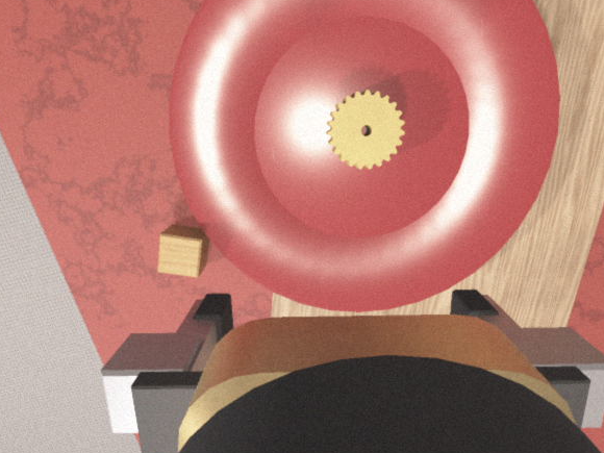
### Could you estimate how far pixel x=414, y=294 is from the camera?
Approx. 29.4 cm

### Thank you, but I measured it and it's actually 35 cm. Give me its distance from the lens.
35 cm

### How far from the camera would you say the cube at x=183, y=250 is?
Approx. 32.2 cm

